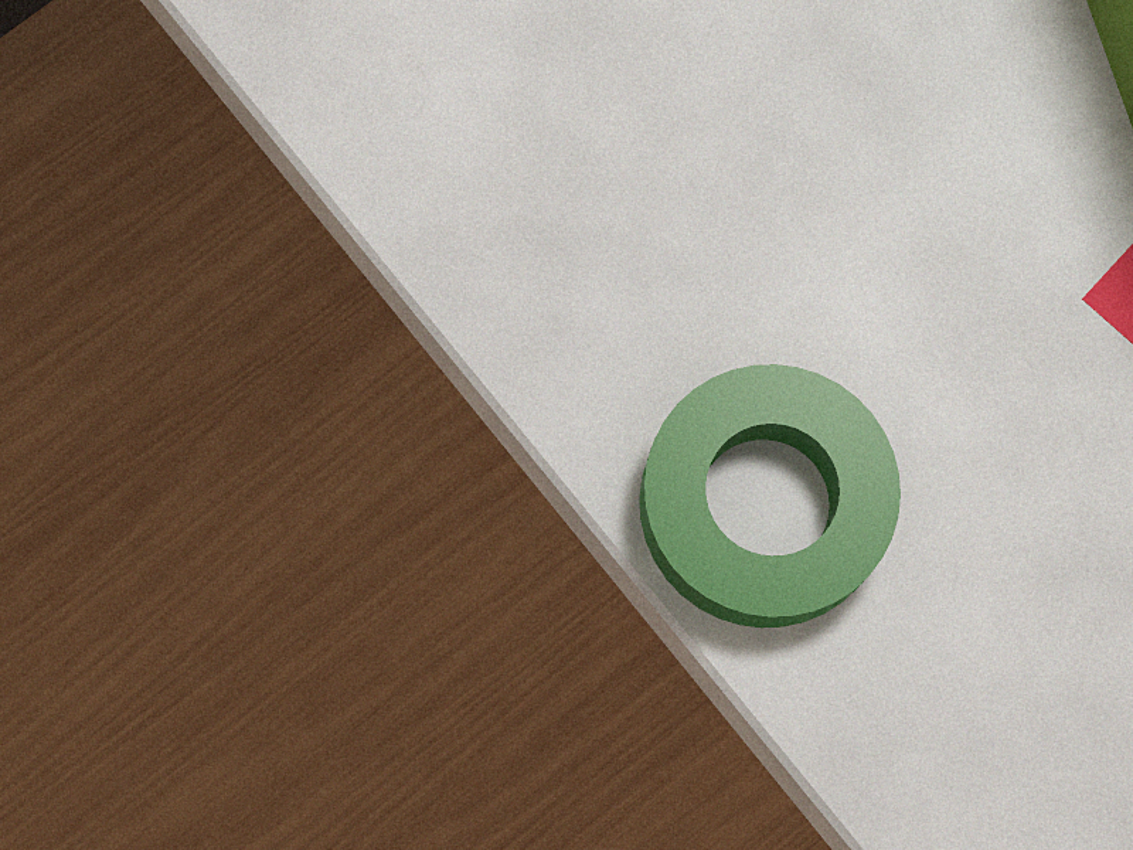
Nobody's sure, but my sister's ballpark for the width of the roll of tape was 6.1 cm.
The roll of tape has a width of 6.2 cm.
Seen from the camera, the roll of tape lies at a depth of 65.6 cm.
